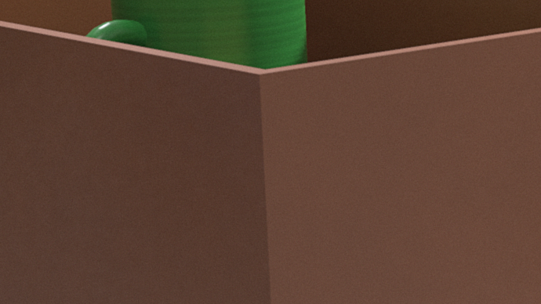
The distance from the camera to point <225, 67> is 66.7 cm.
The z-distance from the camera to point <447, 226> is 69.4 cm.
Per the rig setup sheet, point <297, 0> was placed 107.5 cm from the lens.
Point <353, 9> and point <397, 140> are 41.9 cm apart.
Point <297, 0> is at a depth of 107.5 cm.
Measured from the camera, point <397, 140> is 74.6 cm away.
